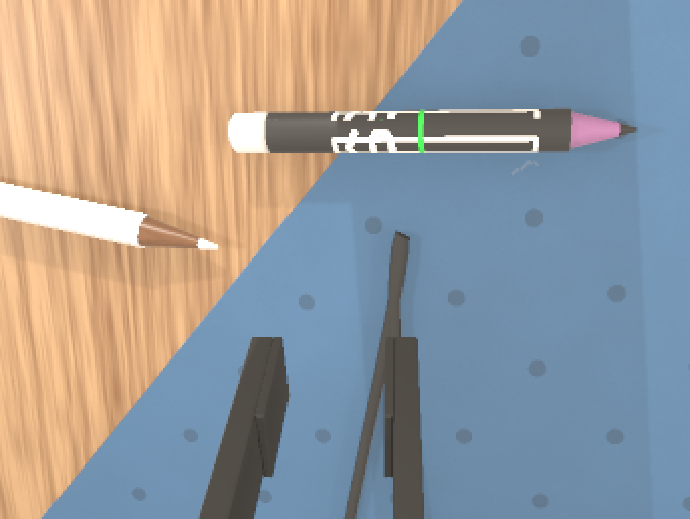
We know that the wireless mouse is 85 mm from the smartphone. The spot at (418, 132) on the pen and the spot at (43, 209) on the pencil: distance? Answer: 104 mm.
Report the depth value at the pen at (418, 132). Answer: 163 mm.
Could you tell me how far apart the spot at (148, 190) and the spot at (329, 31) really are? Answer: 67 mm.
